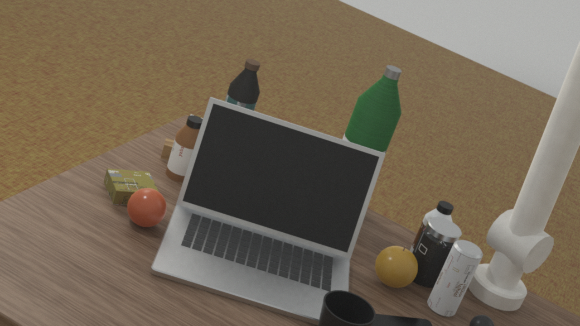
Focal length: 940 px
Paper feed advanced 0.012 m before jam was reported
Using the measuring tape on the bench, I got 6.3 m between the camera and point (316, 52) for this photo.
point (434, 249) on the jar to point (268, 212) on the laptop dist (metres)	0.4
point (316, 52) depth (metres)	6.3
